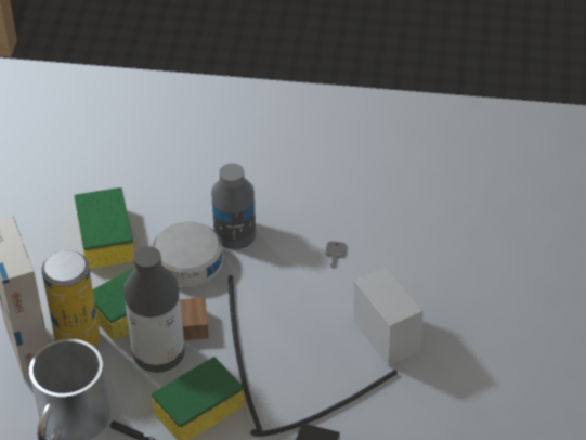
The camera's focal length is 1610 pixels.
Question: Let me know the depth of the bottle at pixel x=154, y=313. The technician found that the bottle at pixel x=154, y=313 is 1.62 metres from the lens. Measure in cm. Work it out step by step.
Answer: Distance from the camera ≈ 162.0 cm (as stated)
So the depth is 162.0 cm.
